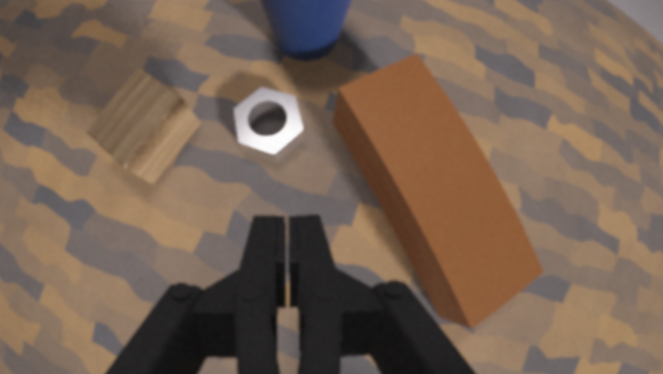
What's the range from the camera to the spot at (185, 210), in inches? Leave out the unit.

8.2

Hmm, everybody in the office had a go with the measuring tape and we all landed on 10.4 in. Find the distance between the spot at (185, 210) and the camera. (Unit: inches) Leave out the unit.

10.4

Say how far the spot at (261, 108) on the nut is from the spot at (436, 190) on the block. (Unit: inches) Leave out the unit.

5.9

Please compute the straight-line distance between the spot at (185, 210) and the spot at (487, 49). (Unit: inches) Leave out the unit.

12.9

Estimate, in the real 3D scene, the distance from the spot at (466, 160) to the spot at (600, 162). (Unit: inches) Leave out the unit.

8.5

